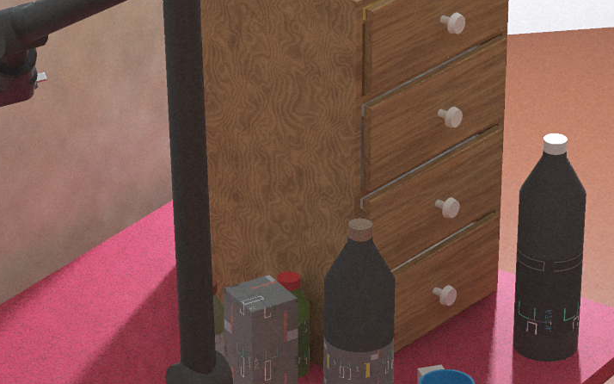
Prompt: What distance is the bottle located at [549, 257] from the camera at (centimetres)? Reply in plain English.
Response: The bottle located at [549, 257] sits about 357 cm away.

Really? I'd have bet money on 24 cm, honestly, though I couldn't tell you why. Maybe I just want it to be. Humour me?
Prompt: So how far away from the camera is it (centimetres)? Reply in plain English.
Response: Somewhere near 357 cm.

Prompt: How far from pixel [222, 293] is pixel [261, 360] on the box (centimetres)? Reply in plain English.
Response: 32 cm

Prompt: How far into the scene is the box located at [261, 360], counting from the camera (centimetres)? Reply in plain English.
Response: It's 341 cm away.

